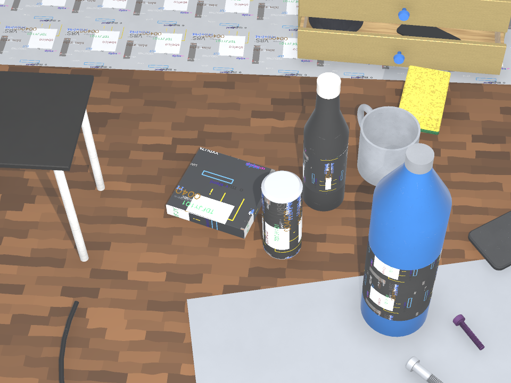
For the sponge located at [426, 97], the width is 0.07 m.
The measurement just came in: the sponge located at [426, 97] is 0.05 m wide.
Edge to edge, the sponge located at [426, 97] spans 0.05 m.
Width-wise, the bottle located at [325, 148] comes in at 0.05 m.
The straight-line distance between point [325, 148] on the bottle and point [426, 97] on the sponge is 0.2 m.
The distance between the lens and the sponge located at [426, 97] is 1.11 m.
